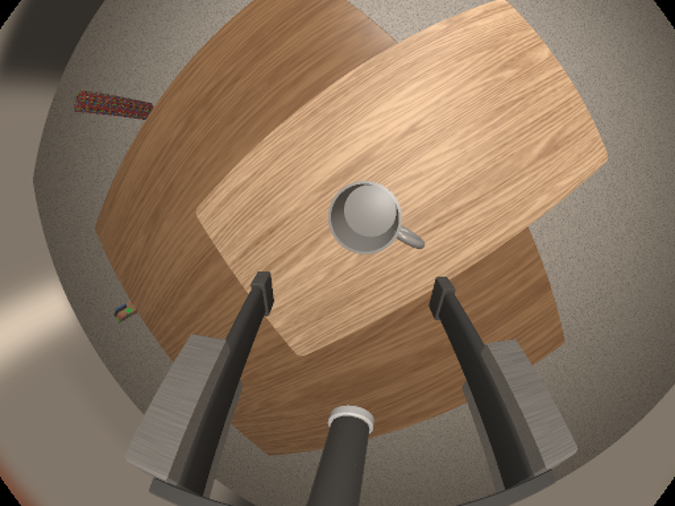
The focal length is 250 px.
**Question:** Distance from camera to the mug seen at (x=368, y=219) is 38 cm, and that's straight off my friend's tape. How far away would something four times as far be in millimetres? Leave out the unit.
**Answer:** 1520

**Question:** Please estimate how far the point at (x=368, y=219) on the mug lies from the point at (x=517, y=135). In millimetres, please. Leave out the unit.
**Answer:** 288

